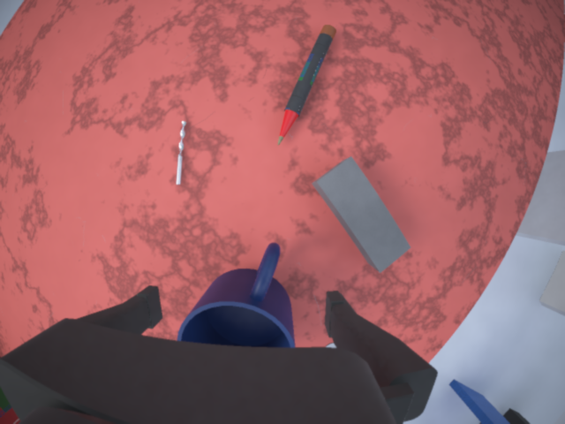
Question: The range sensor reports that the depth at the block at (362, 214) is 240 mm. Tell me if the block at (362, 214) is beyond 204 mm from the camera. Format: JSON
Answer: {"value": true}

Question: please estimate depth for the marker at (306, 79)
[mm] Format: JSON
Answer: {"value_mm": 251}

